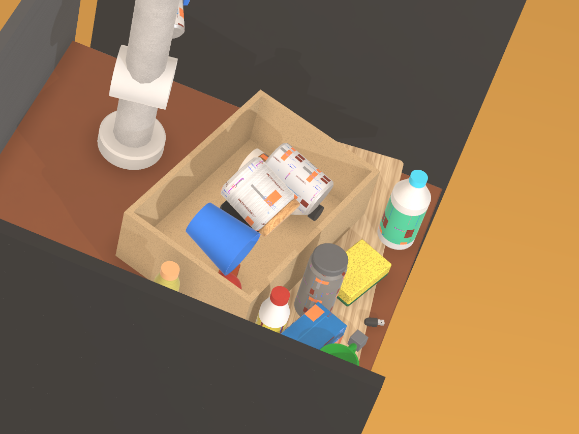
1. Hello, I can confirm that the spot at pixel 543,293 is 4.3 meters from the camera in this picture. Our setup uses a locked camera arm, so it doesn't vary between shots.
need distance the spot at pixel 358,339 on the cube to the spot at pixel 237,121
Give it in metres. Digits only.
0.45
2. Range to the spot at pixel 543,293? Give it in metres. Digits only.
4.3
